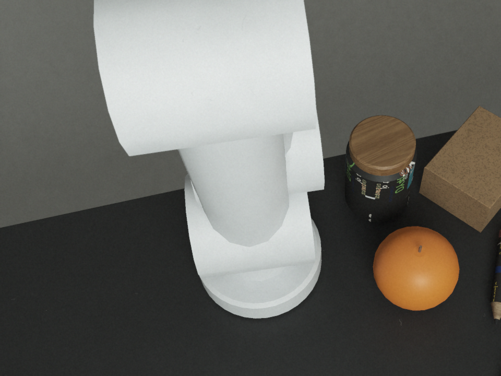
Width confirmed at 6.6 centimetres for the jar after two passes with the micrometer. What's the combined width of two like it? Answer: 13.2 centimetres.
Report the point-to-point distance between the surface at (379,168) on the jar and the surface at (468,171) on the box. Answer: 11.2 centimetres.
